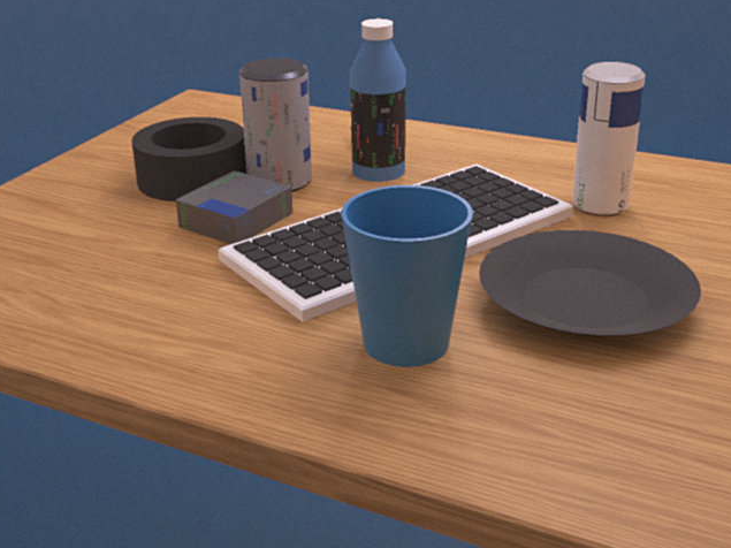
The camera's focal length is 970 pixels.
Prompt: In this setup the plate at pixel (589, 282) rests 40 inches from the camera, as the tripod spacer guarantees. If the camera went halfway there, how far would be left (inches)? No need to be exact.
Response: 20 inches.

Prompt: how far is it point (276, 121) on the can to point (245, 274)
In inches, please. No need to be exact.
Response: About 10 inches.

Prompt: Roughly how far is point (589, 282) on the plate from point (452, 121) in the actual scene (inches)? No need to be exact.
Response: About 109 inches.

